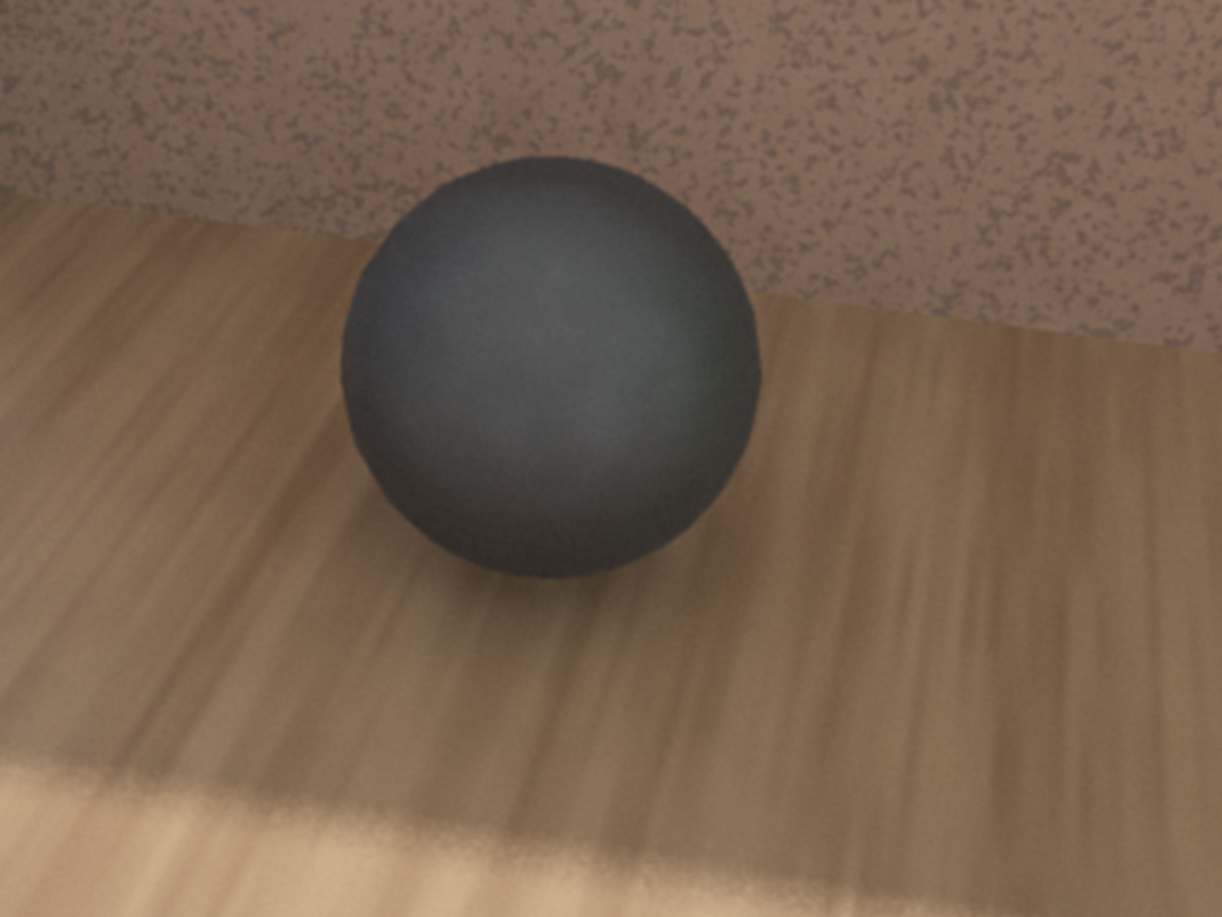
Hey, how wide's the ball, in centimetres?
4.1cm.
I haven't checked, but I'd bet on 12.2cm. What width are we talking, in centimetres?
4.1cm.
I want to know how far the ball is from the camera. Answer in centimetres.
17.9cm.
